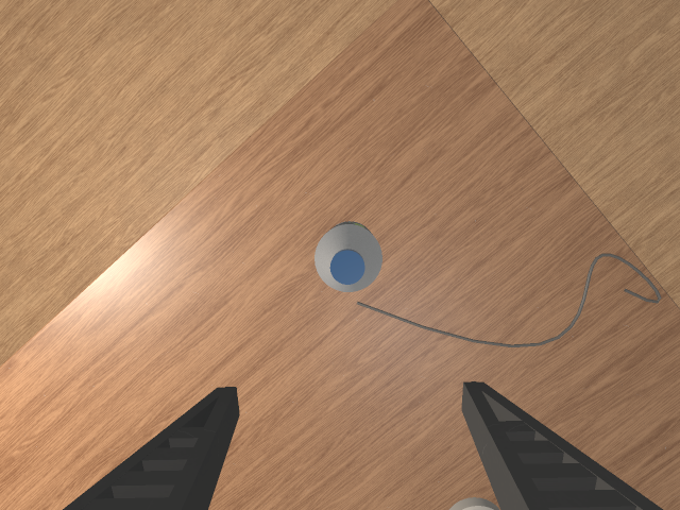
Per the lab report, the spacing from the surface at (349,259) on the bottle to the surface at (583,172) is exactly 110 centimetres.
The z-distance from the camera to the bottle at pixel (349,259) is 33.7 centimetres.
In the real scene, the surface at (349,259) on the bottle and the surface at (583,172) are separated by 110 centimetres, point to point.
